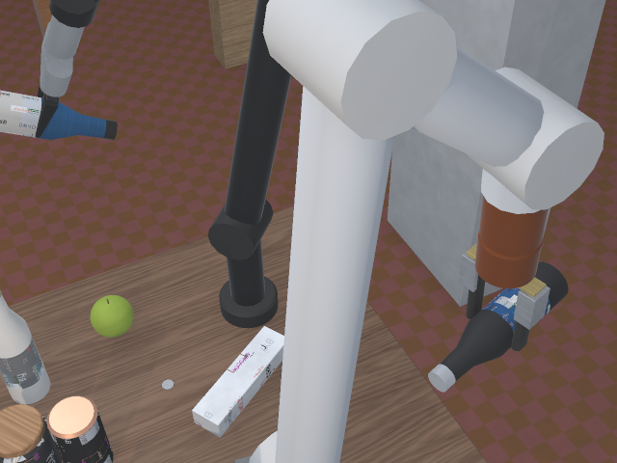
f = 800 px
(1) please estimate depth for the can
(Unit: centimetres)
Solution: 104
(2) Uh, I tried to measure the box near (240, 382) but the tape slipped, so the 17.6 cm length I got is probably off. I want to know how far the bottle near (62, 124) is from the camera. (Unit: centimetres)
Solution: 119.4
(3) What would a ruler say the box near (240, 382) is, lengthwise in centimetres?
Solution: 18.8
